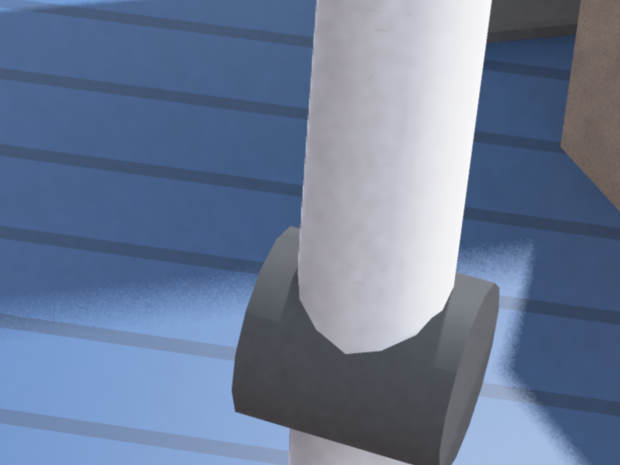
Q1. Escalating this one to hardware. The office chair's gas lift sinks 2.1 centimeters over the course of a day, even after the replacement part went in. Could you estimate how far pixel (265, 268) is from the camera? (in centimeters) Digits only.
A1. 57.5

